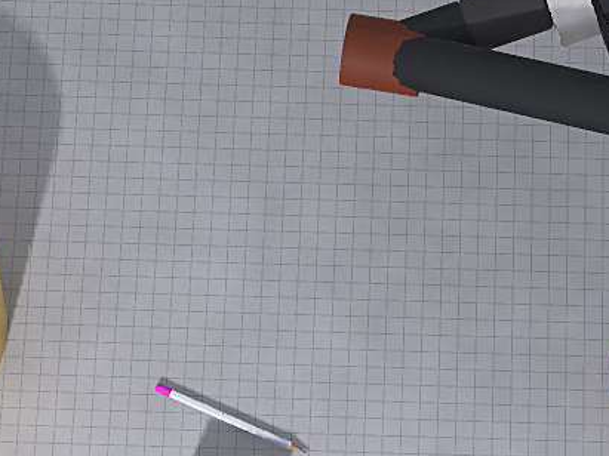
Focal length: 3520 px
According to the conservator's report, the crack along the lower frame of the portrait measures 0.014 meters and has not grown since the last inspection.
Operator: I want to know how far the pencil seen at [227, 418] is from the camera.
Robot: 2.93 meters
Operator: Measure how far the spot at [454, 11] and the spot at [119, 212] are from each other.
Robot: 0.37 meters
